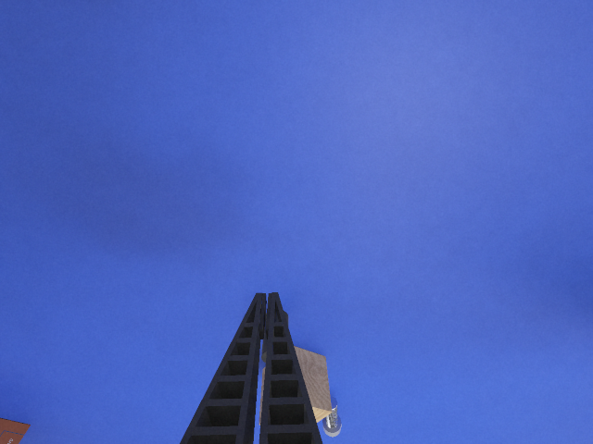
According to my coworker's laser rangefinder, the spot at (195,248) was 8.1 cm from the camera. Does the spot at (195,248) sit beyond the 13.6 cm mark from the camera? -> no
